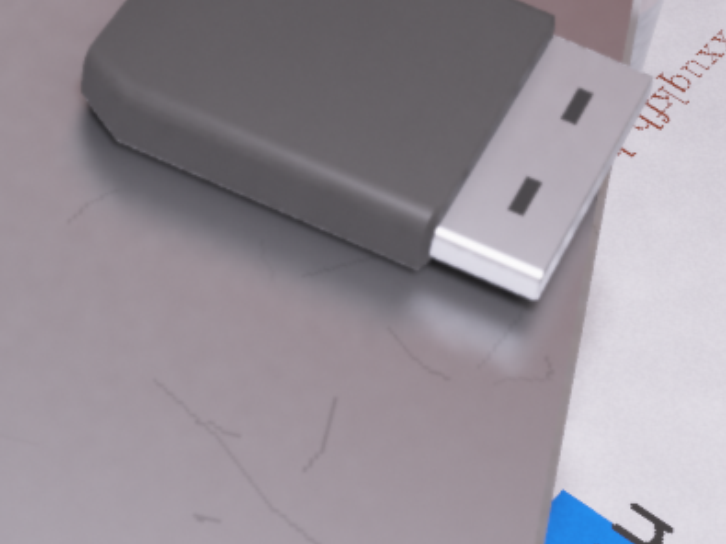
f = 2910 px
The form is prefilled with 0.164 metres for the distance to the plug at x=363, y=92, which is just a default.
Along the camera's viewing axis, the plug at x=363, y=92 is 0.299 metres out.
